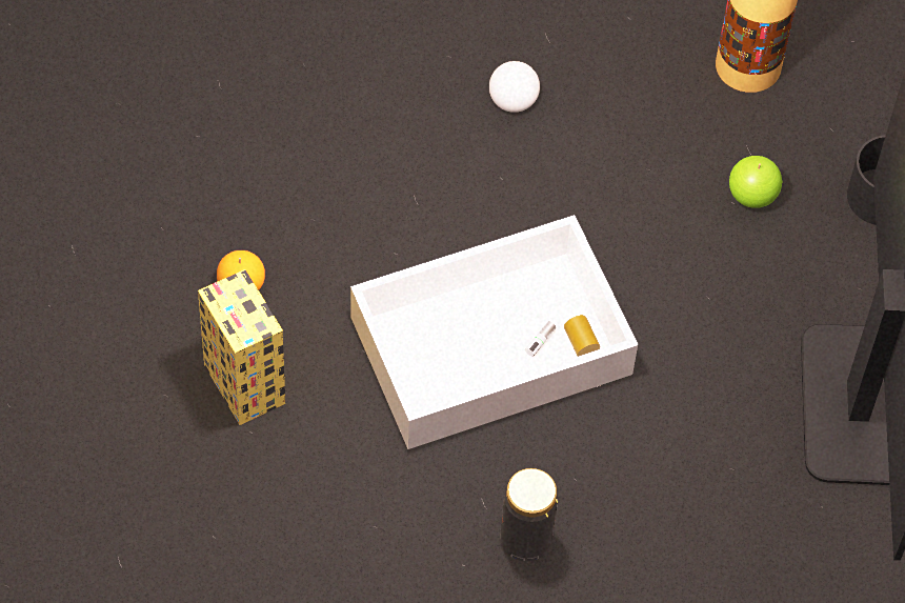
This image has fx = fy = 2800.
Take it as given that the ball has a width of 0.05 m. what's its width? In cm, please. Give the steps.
True size ≈ 5.0 cm, as given
Answer: 5.0 cm
